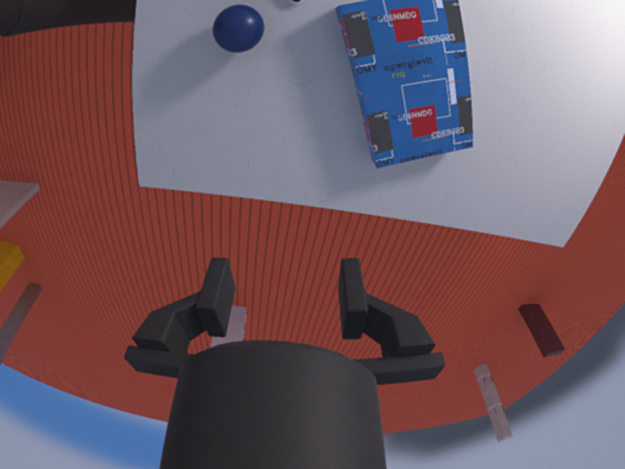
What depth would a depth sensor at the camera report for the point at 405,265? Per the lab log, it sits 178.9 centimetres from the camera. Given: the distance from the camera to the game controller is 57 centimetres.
178.9 centimetres
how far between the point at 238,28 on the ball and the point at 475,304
244 centimetres
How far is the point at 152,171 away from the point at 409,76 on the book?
43.6 centimetres
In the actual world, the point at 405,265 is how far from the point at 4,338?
306.4 centimetres
